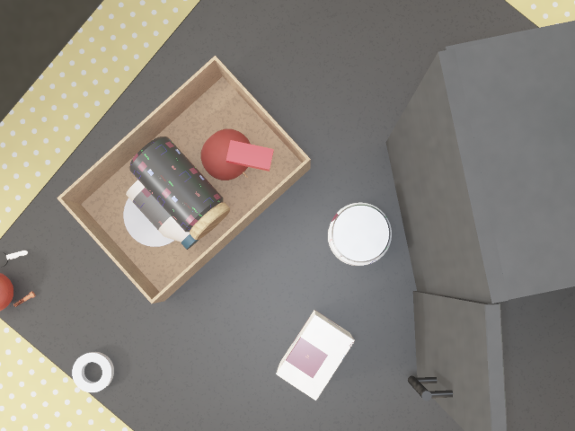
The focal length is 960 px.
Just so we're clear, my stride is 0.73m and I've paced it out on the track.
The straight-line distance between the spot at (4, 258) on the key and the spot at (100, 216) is 0.16m.
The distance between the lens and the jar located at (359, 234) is 1.34m.
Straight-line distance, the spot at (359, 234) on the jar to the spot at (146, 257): 0.34m.
